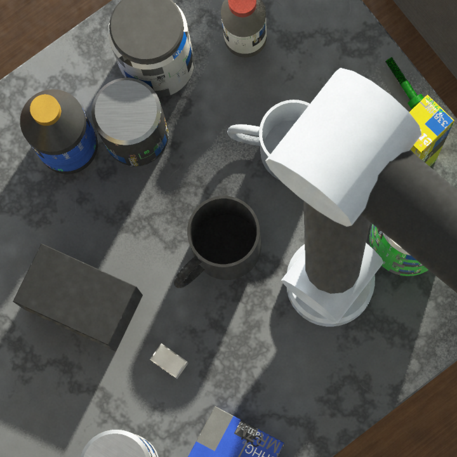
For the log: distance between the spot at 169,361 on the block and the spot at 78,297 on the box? 0.12 m.
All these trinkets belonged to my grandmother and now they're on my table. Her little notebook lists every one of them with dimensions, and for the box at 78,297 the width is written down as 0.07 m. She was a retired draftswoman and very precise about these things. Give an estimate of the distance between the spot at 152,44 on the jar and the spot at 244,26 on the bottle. 0.11 m.
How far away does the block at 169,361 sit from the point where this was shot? 1.53 m.
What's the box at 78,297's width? 0.07 m.
